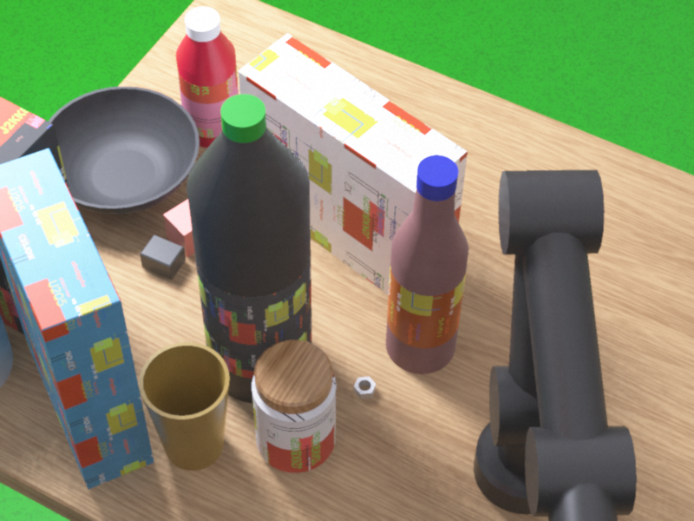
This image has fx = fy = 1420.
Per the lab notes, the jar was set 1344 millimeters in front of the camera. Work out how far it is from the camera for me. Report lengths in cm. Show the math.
Depth ≈ 134.4 cm (given)
No estimate is needed, so the answer is 134.4 cm.
